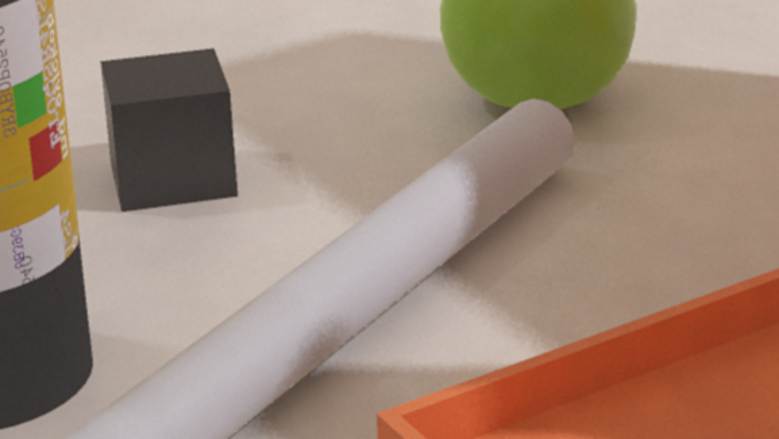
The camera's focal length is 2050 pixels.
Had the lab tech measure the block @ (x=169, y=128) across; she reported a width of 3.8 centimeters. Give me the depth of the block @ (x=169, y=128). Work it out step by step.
True span = 3.8 cm, as given
Endpoints: (109, 136), (231, 122)
Apparent span = sqrt((231 - 109)^2 + (136 - 122)^2) = 123 px
Depth = focal length * true span / apparent span = 2050 * 3.8 / 123 = 63.3 cm
